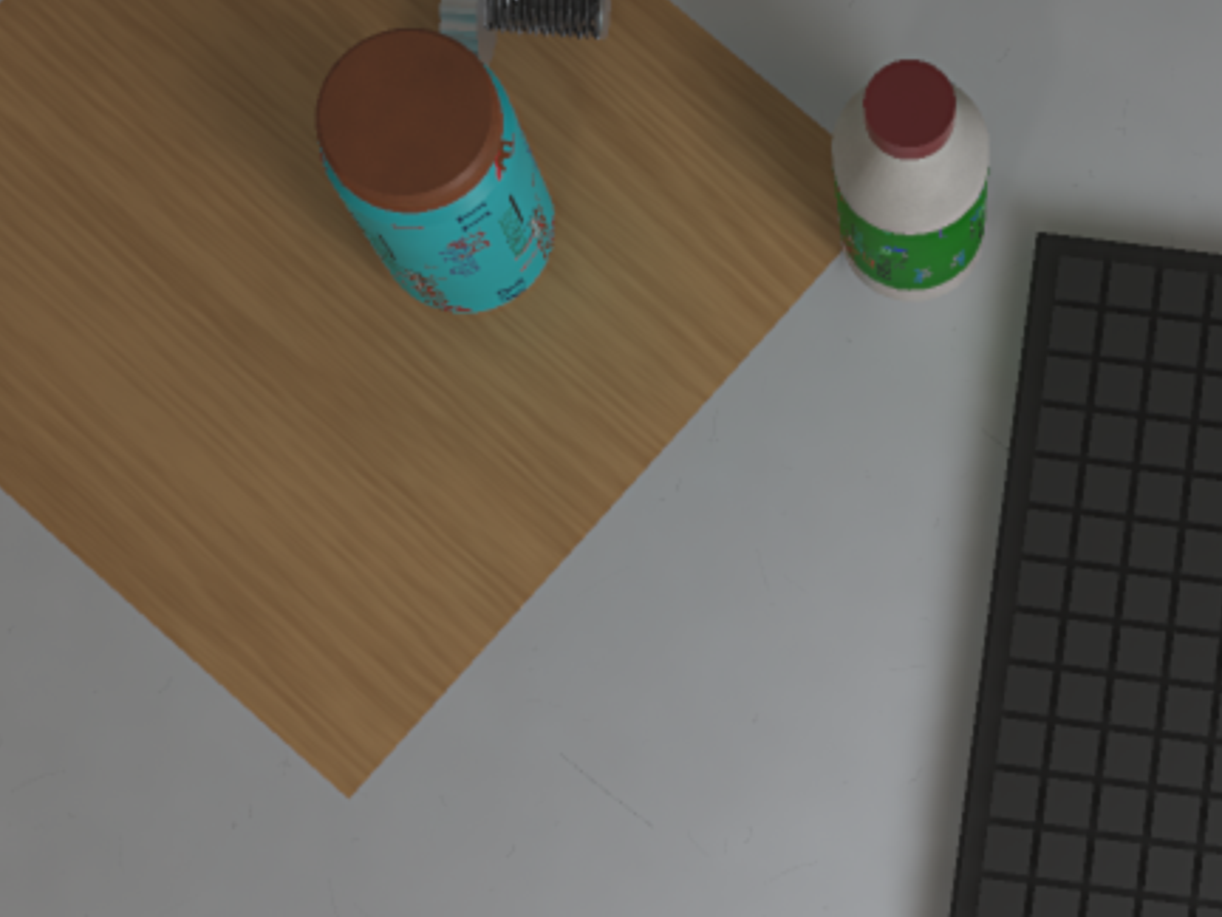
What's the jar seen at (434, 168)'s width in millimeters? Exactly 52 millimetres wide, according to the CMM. 52 millimetres.
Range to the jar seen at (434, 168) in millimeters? 776 millimetres.
